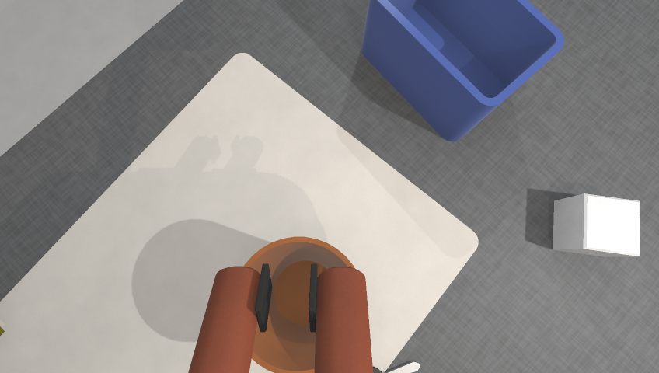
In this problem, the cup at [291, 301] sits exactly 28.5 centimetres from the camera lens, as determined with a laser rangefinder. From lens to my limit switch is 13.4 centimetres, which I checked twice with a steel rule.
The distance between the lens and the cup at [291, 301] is 28.5 centimetres.
